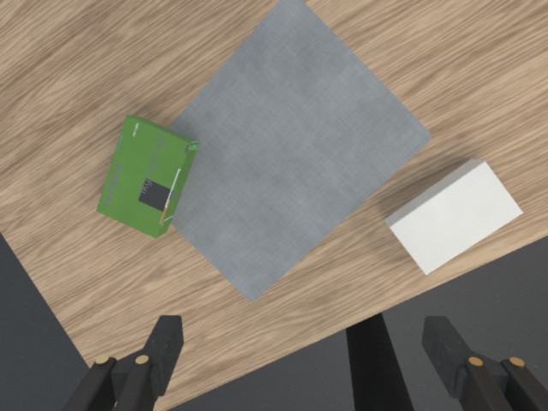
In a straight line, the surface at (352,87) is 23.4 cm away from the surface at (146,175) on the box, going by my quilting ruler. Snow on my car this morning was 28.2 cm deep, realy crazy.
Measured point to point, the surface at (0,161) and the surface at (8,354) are 112.5 cm apart.
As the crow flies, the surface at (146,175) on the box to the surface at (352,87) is 23.4 cm.
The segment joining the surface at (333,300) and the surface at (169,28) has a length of 34.9 cm.
